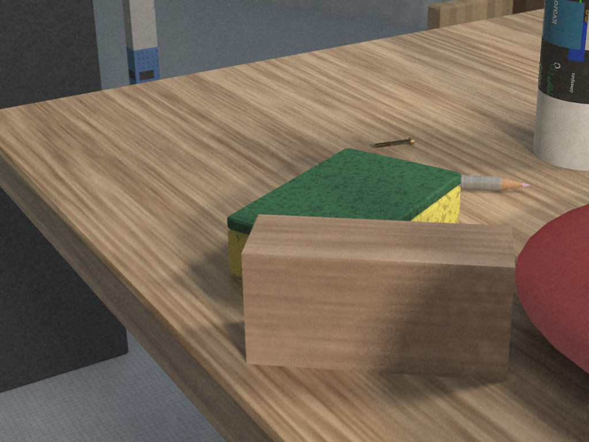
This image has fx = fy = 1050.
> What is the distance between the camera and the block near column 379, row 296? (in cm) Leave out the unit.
40.4
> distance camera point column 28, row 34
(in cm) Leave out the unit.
141.4
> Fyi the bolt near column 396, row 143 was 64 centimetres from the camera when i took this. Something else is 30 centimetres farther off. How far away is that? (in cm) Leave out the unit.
94
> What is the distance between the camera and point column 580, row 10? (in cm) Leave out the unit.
56.7
